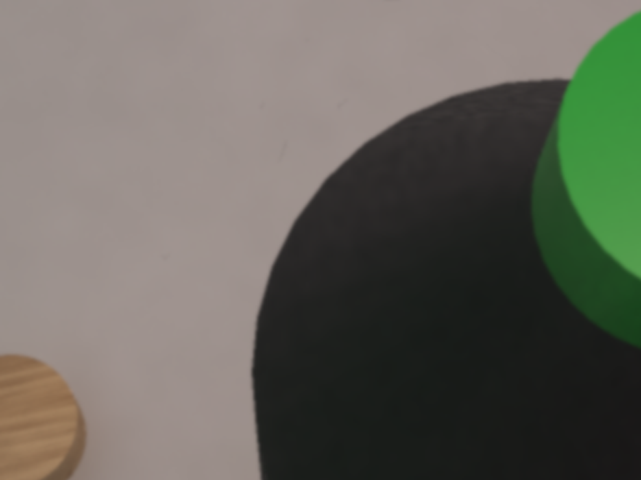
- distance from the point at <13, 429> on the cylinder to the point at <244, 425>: 7 centimeters
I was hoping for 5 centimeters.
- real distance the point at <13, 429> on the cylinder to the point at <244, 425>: 7 centimeters
